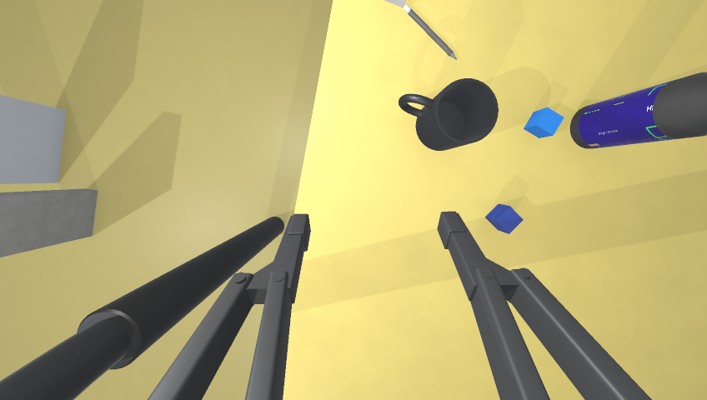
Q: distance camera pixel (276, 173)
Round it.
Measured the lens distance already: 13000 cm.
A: I think there's been a mix-up: it looks like 124 cm, not 13000 cm.
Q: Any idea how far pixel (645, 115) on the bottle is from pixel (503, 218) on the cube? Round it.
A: 18 cm
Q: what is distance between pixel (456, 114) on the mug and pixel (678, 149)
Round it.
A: 33 cm
